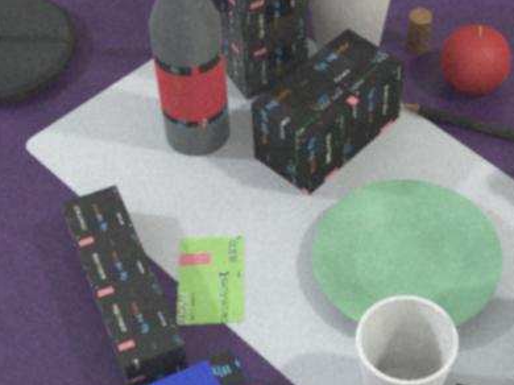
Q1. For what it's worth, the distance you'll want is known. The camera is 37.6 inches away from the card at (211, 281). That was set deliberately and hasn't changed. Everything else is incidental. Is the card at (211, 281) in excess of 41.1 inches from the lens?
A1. no

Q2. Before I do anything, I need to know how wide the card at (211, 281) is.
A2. 2.1 inches wide.

